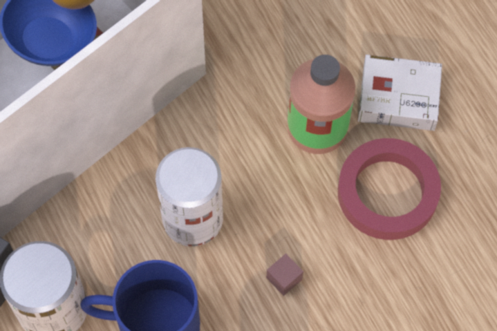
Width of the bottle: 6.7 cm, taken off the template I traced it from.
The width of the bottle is 6.7 cm.
